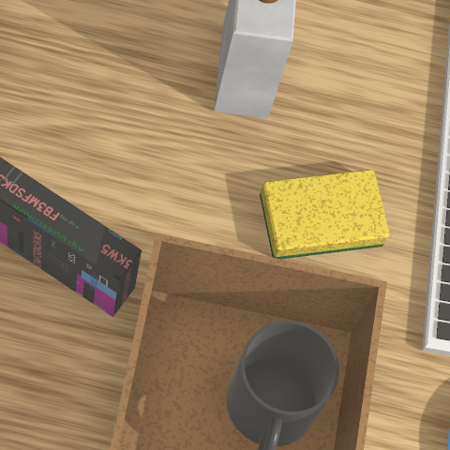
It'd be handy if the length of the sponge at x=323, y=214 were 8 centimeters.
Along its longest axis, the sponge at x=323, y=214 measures 11 centimeters.
